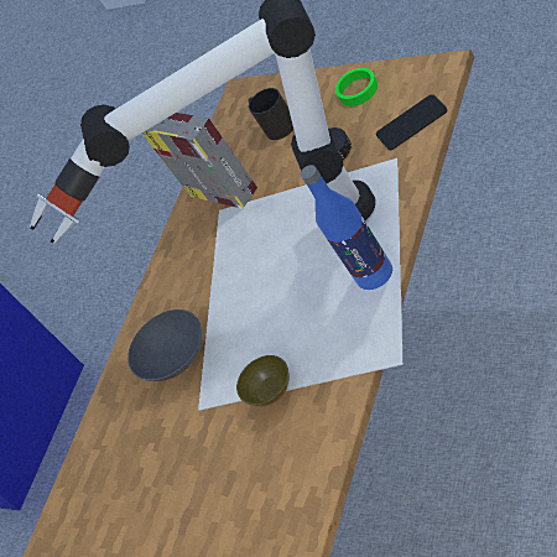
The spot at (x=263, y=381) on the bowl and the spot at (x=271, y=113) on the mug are 0.65 m apart.
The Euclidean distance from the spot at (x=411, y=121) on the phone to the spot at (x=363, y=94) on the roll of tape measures 0.15 m.
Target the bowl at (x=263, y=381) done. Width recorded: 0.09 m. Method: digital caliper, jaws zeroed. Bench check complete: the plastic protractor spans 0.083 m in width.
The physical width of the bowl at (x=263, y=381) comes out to 0.09 m.
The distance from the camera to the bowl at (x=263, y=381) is 2.1 m.
